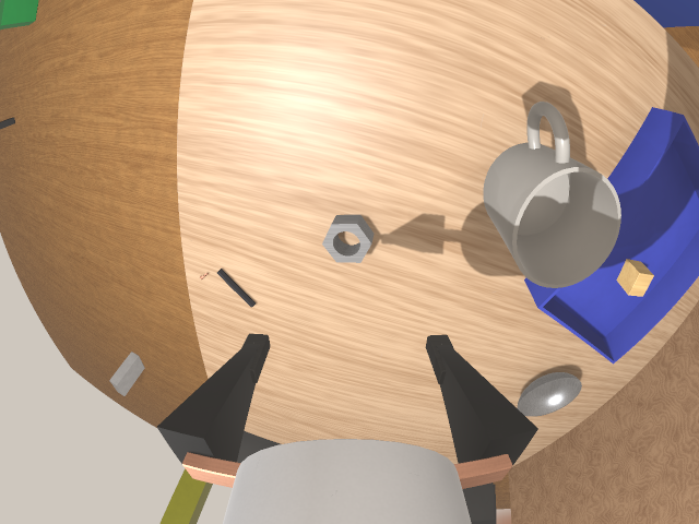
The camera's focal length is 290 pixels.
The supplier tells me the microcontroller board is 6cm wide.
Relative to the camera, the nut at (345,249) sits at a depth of 27cm.
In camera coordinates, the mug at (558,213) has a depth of 21cm.
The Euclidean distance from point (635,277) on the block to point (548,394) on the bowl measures 24cm.
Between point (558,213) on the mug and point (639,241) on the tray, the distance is 13cm.
